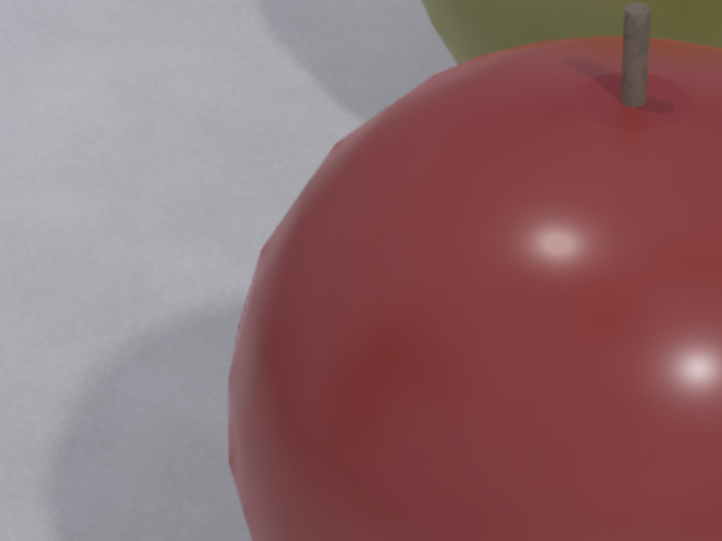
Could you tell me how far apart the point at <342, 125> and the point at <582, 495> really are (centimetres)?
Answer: 16.7
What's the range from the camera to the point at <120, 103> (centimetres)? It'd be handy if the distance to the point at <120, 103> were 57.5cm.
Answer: 61.1
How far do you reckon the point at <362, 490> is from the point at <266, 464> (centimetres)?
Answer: 1.5
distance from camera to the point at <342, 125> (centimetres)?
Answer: 60.7
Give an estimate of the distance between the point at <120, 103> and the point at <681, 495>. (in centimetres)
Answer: 18
